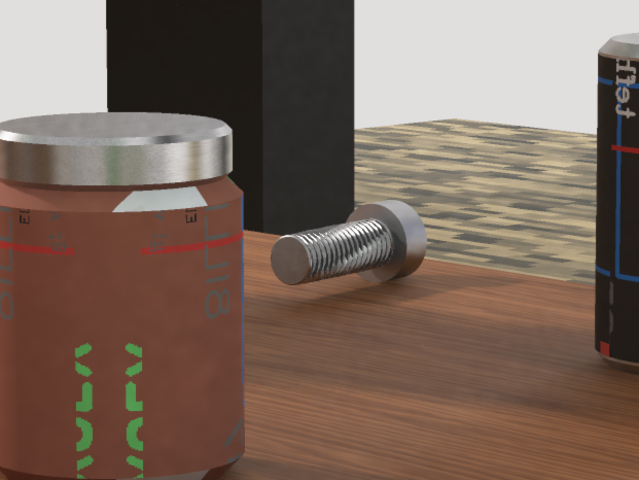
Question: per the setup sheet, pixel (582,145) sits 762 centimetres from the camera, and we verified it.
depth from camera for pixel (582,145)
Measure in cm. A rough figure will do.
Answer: 762 centimetres

